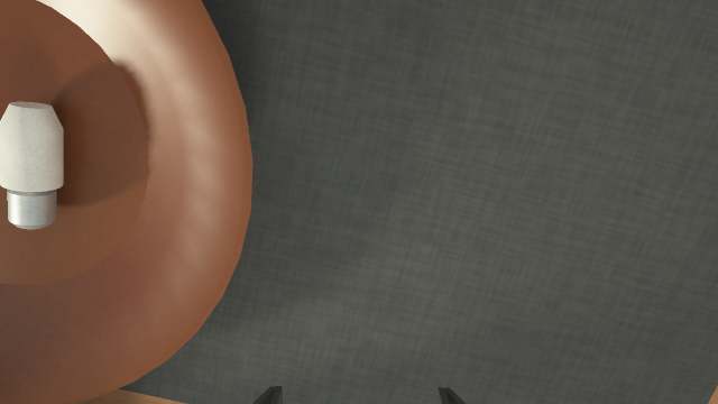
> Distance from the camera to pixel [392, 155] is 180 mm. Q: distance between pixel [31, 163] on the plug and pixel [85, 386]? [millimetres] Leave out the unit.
81
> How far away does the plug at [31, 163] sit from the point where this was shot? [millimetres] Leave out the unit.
160
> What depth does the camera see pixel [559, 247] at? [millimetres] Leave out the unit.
190
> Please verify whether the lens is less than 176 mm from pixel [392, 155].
no
